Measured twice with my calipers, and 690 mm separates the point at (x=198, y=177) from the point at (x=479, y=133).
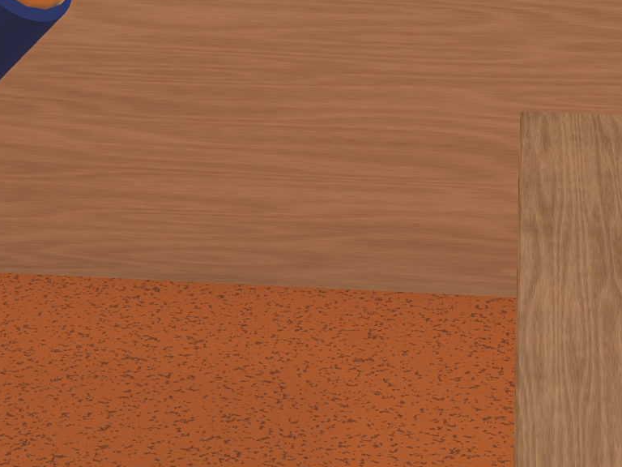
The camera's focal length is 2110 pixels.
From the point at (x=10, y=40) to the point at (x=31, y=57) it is 3983 mm.
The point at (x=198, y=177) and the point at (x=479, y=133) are 690 mm apart.
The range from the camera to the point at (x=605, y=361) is 1970 mm.
